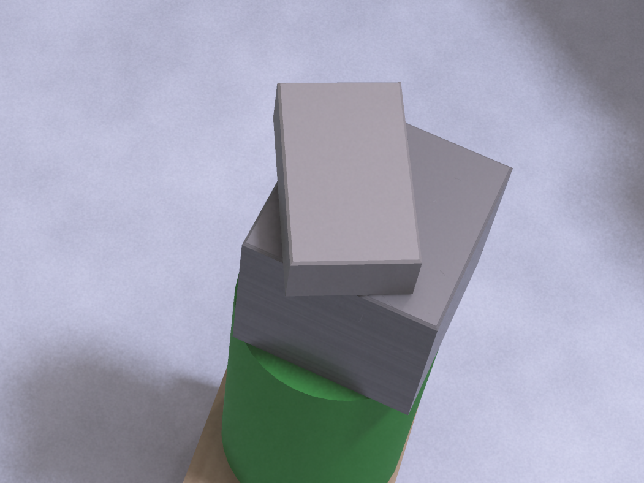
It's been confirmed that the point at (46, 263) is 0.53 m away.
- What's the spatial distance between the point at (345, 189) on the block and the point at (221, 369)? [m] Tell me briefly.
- 0.2 m
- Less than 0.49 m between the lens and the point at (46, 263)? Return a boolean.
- False
